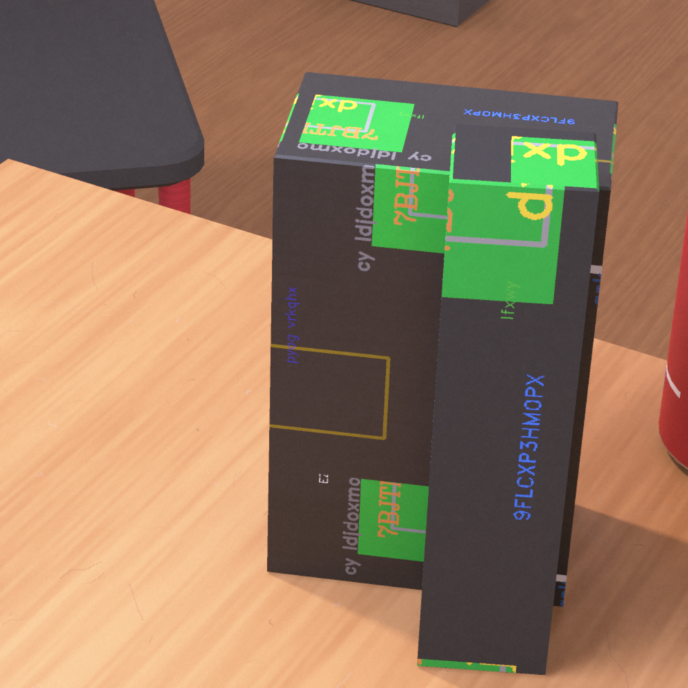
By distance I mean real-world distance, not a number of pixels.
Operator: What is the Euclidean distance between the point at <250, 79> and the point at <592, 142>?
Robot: Approx. 238.3 centimetres
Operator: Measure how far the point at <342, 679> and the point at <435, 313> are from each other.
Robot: Approx. 12.6 centimetres
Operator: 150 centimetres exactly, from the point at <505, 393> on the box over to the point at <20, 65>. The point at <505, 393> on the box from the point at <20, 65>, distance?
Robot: 150 centimetres
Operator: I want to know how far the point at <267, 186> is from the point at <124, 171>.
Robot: Approx. 100 centimetres
